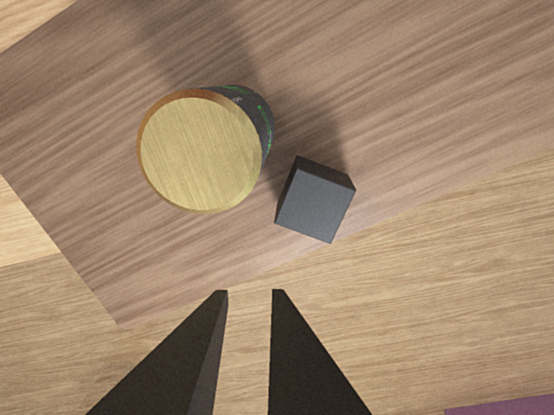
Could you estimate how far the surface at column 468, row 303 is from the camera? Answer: 1353 millimetres
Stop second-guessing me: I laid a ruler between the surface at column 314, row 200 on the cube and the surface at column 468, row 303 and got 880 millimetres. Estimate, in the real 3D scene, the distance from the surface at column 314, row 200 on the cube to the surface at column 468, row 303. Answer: 880 millimetres
